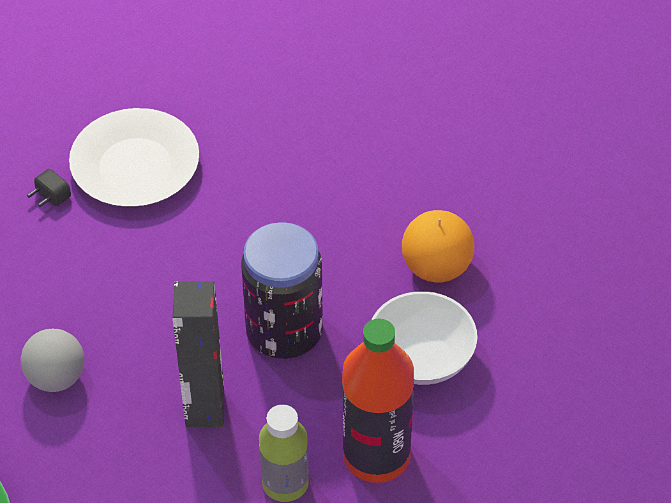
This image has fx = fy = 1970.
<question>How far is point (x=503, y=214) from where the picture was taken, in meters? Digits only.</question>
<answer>2.2</answer>
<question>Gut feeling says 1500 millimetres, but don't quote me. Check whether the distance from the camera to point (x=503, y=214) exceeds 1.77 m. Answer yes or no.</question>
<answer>yes</answer>
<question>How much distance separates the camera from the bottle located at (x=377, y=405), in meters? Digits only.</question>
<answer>1.87</answer>
